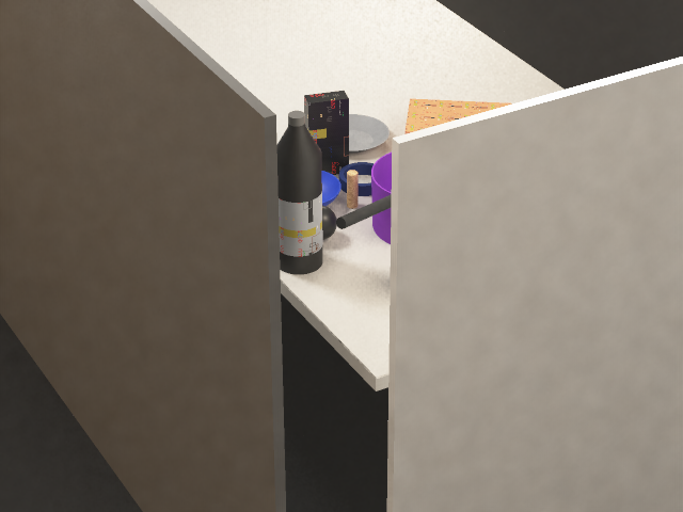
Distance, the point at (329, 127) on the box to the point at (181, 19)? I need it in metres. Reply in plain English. Between the point at (329, 127) on the box and the point at (181, 19), the distance is 0.82m.
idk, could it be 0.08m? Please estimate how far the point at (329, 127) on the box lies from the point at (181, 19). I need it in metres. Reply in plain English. A string stretched from the point at (329, 127) on the box to the point at (181, 19) would measure 0.82m.
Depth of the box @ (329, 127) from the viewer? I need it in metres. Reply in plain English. The camera is separated from the box @ (329, 127) by 3.6m.
